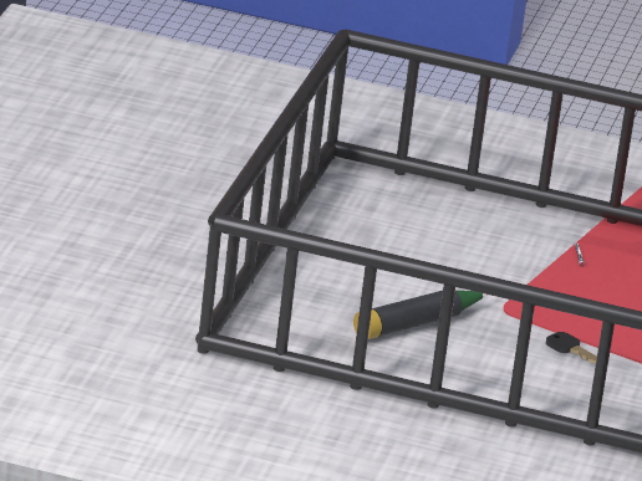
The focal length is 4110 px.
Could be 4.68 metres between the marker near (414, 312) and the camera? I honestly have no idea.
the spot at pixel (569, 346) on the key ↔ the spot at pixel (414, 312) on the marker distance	0.1 metres
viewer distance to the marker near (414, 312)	2.68 metres
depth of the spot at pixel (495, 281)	2.55 metres
